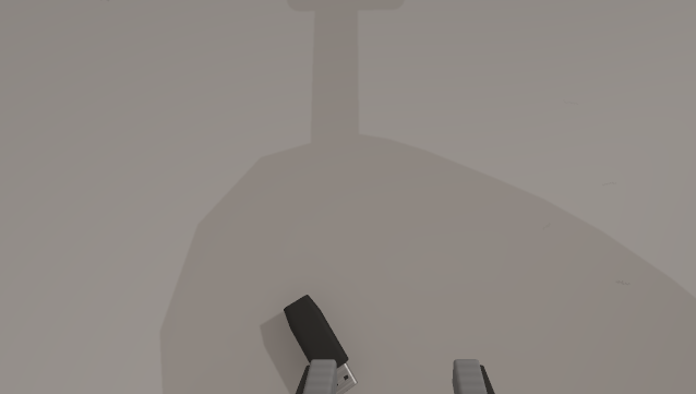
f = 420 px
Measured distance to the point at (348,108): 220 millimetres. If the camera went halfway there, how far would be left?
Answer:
110 millimetres.
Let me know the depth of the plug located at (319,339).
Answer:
167 millimetres.
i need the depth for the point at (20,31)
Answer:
219 millimetres.
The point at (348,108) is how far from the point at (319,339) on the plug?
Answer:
116 millimetres.
